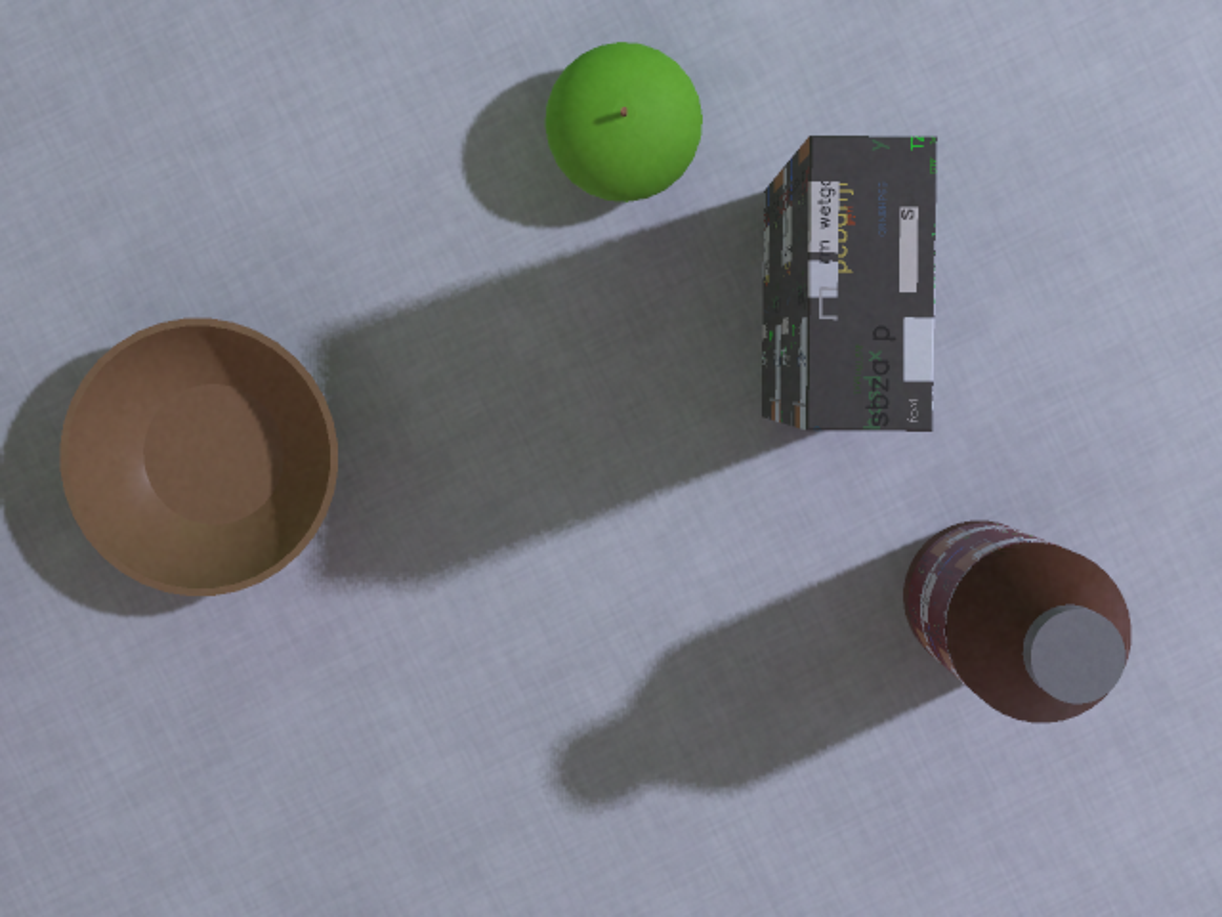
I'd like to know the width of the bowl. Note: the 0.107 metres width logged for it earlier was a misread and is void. around 0.106 metres
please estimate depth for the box around 0.649 metres
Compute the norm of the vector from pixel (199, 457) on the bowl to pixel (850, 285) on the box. around 0.313 metres
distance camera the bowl around 0.846 metres
